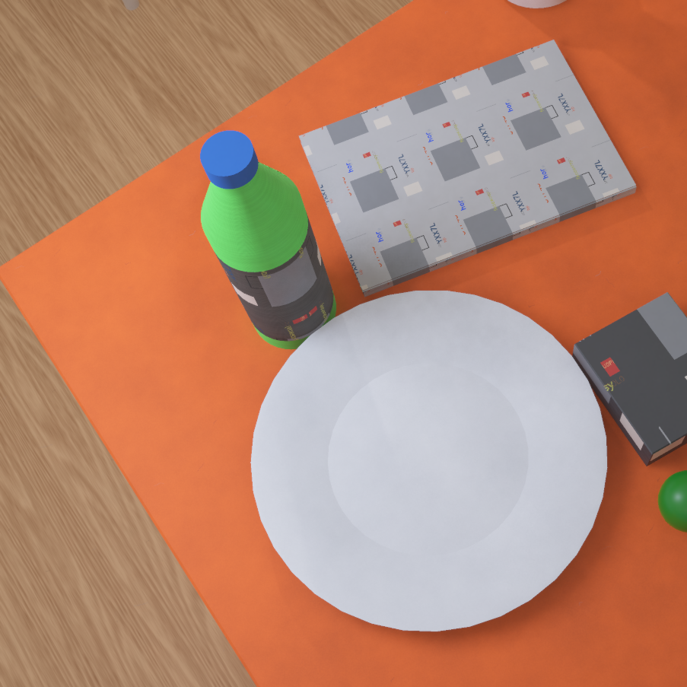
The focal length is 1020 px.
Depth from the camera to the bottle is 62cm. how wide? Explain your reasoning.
Distance = 62.0 cm (from the question)
Endpoints: (219, 260), (306, 215)
Span in pixels = sqrt((306 - 219)^2 + (260 - 215)^2) = 98 px
True span = distance * span in pixels / focal length = 62.0 * 98 / 1020 = 6.0 cm
